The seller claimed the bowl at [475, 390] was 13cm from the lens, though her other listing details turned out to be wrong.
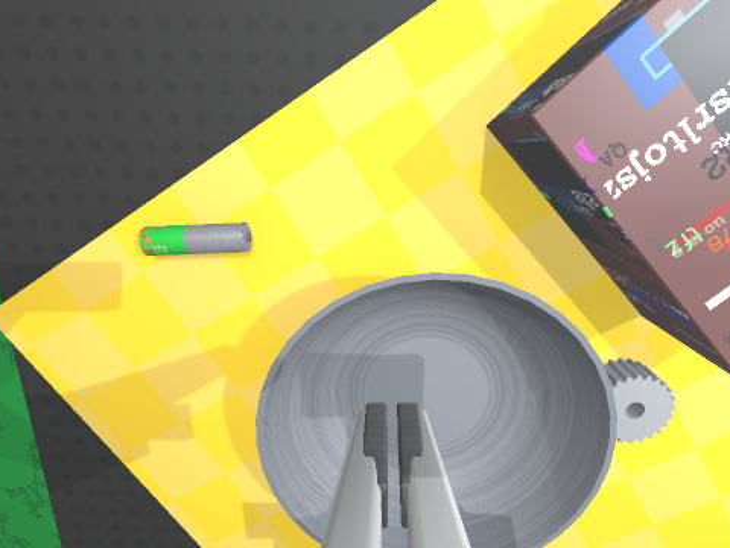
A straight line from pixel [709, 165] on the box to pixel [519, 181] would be 7.6cm long.
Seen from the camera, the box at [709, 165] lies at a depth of 13.1cm.
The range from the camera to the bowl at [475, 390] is 22.5cm.
